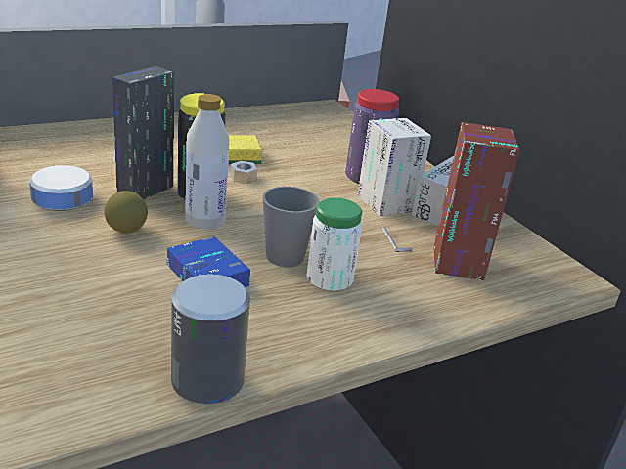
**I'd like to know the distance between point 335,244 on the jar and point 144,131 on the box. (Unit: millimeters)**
About 342 mm.

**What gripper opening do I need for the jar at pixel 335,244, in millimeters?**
About 57 mm.

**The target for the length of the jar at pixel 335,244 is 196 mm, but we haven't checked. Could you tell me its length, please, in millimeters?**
About 114 mm.

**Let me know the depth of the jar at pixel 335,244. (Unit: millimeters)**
About 841 mm.

